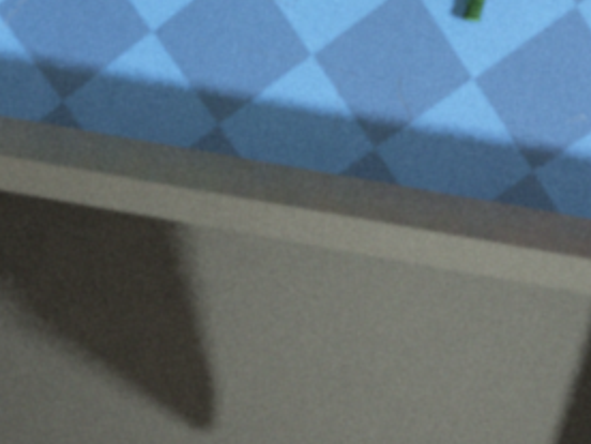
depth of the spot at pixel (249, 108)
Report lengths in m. ~0.196 m
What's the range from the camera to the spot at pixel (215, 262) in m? ~0.198 m
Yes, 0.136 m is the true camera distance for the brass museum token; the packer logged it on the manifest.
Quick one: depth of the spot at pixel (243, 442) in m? ~0.205 m
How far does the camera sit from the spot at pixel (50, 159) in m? ~0.133 m
